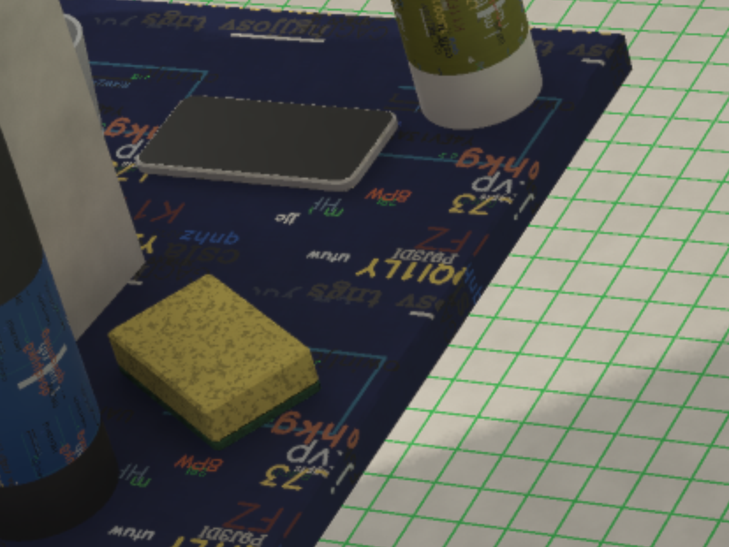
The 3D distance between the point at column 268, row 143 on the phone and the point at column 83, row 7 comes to 25 centimeters.
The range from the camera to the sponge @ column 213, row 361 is 236 centimeters.
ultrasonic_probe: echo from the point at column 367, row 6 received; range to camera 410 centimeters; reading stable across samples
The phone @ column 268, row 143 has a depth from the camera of 253 centimeters.
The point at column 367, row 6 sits 410 centimeters from the camera.
